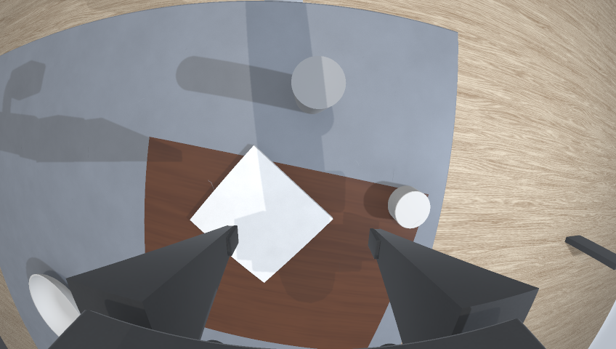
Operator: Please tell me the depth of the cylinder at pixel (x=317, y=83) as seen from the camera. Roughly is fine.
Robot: 0.15 metres.
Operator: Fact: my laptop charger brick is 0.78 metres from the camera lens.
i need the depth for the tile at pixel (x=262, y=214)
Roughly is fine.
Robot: 0.25 metres.
